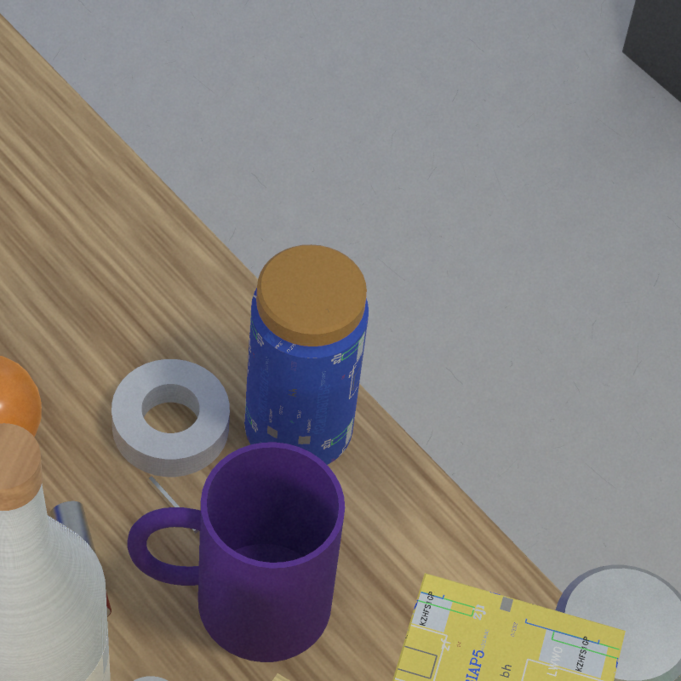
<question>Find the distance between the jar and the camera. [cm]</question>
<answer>Approx. 110.1 cm</answer>
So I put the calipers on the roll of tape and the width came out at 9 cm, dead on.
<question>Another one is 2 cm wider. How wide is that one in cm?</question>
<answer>11 cm</answer>
